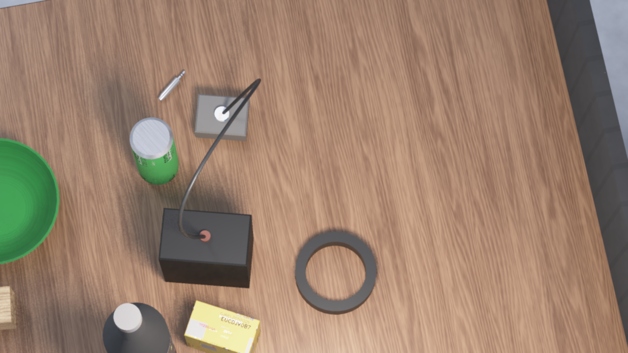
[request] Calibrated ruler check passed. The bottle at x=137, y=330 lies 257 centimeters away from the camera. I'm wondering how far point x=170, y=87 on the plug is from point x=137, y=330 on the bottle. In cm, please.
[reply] ~55 centimetres
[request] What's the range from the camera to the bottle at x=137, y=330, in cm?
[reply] 257 centimetres
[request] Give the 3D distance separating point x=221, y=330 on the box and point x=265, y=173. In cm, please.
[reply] ~29 centimetres
